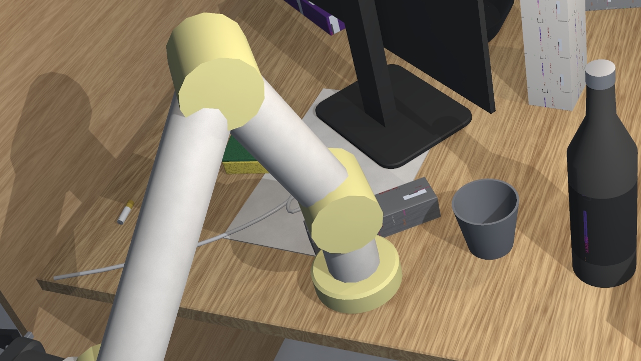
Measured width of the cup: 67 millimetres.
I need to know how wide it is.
67 millimetres
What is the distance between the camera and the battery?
Roughly 1177 millimetres
